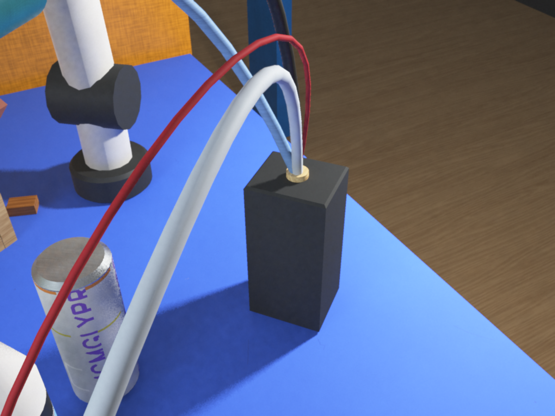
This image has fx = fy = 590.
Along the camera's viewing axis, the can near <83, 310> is 15.4 inches out.
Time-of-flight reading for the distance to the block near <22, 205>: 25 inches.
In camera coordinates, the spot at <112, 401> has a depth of 6.2 inches.
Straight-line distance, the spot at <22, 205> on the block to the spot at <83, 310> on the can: 11.7 inches.
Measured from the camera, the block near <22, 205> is 25 inches away.
